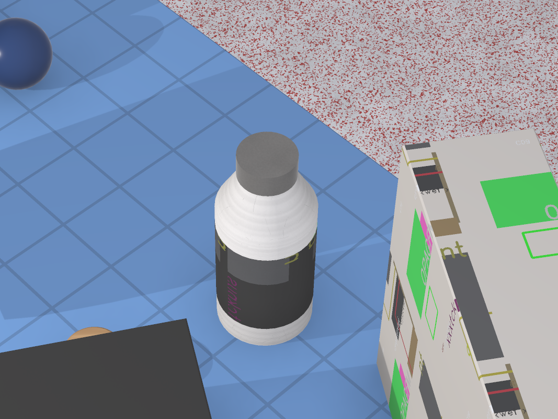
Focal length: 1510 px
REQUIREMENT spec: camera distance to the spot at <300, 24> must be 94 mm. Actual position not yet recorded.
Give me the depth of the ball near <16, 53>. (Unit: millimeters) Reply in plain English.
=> The depth of the ball near <16, 53> is 881 mm.
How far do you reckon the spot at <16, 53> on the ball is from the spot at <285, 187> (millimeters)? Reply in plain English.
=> Measured in 3D, the distance from the spot at <16, 53> on the ball to the spot at <285, 187> is 239 mm.
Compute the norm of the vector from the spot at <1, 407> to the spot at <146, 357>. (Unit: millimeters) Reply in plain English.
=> A string stretched from the spot at <1, 407> to the spot at <146, 357> would measure 71 mm.
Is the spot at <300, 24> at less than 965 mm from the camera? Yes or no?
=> No
